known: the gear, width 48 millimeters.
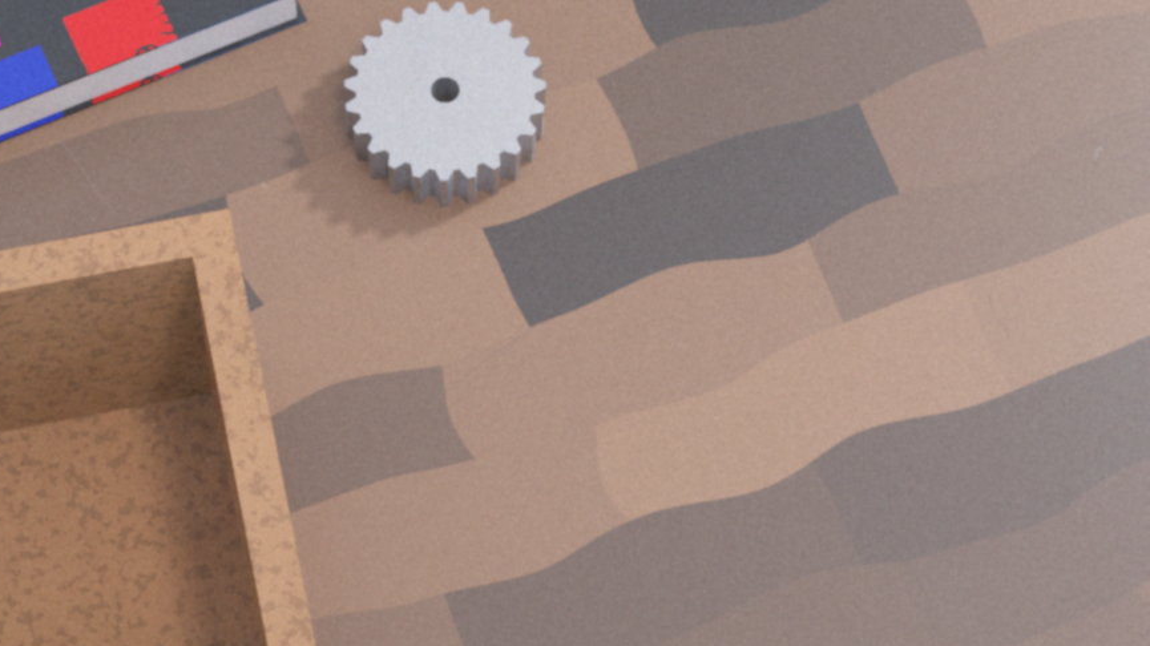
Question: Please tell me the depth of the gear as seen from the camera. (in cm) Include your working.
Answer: Real span = 4.8 cm (given)
Edge pixels: (346, 105), (544, 105)
Apparent span = 544 - 346 = 198 px
Focal length ≈ 3840 px
Depth = focal length * real span / apparent span = 3840 * 4.8 / 198 = 93.1 cm
